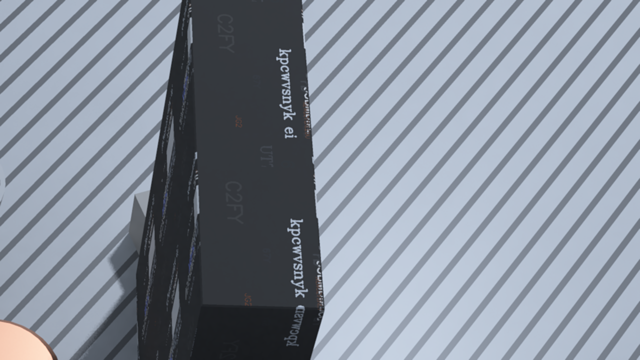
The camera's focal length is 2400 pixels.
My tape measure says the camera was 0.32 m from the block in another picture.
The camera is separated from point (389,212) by 1.57 m.
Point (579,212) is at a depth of 1.59 m.
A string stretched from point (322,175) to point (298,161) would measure 0.37 m.
